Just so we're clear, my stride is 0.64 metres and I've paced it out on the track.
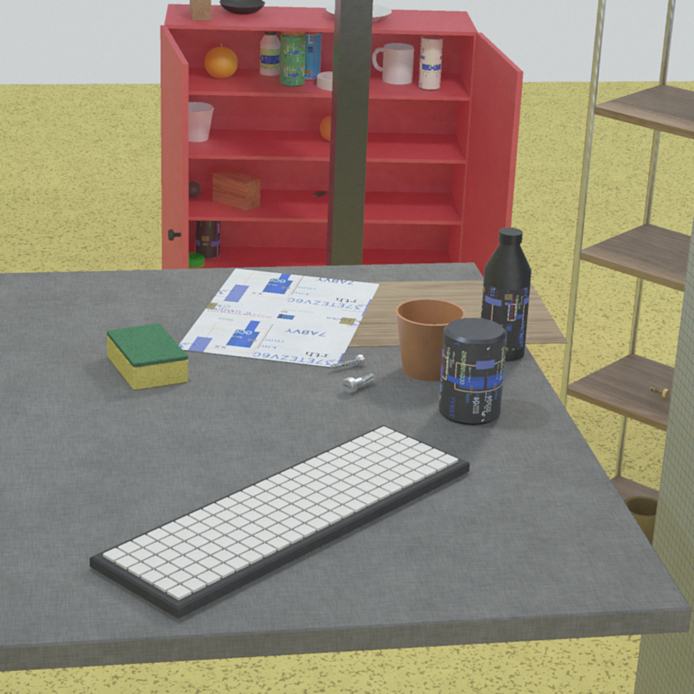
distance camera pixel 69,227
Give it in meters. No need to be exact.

Approx. 5.1 metres.

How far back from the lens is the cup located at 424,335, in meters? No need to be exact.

Approx. 2.1 metres.

